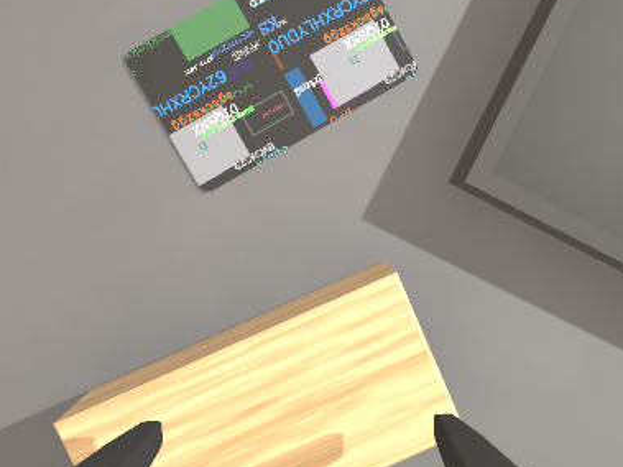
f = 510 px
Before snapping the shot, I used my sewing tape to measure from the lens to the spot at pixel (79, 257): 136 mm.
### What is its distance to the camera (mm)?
Depth: 136 mm.

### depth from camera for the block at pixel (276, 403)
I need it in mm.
Depth: 118 mm.

